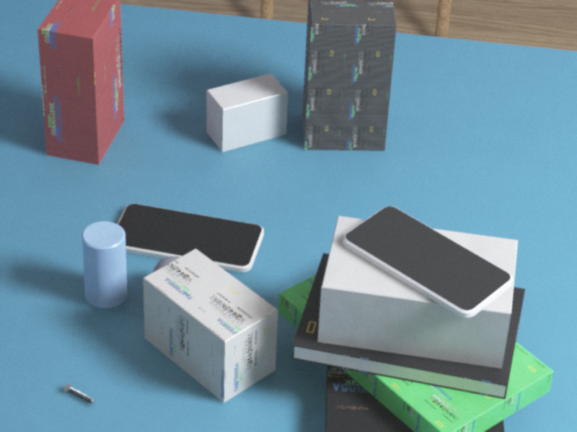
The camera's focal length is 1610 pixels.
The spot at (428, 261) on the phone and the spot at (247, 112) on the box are 0.4m apart.
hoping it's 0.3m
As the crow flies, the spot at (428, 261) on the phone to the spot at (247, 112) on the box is 0.4m.
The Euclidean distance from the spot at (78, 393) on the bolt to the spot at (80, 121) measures 0.4m.
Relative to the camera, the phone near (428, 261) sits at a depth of 1.4m.
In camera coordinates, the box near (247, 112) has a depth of 1.8m.
